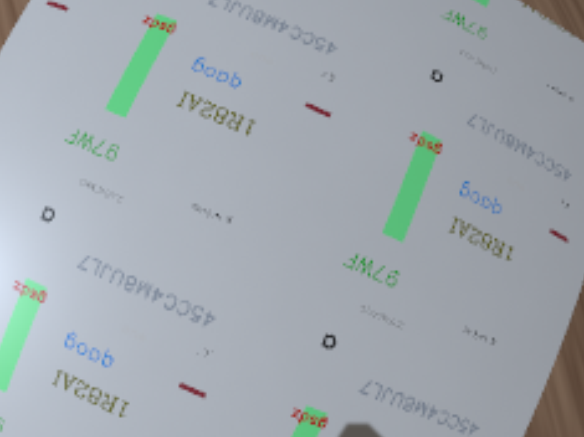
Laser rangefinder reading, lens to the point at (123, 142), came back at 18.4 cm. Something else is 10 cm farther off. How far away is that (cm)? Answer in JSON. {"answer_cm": 28.4}
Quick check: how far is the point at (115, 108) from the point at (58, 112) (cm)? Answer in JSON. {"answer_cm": 2.2}
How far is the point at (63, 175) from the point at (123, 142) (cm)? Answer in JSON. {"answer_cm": 2.4}
